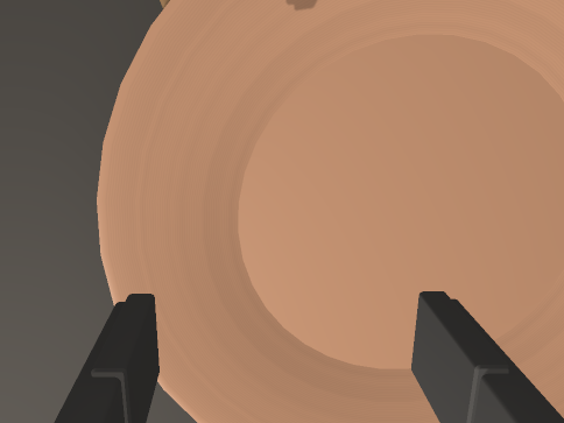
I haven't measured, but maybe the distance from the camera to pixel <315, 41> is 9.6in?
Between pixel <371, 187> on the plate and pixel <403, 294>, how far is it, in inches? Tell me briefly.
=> About 2.1in apart.
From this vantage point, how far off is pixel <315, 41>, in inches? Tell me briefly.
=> That's 7.3in.
